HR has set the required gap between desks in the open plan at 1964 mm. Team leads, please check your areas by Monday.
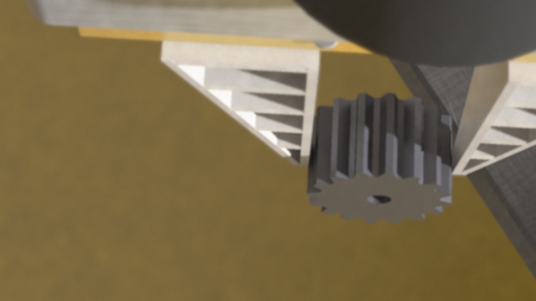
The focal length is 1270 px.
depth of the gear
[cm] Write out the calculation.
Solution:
Physical span ≈ 3.5 cm
Opposite edges: (308, 157), (450, 158)
Span in pixels = sqrt((450 - 308)^2 + (158 - 157)^2) = 142 px
Depth = focal length * physical span / span in pixels = 1270 * 3.5 / 142 = 31.3 cm
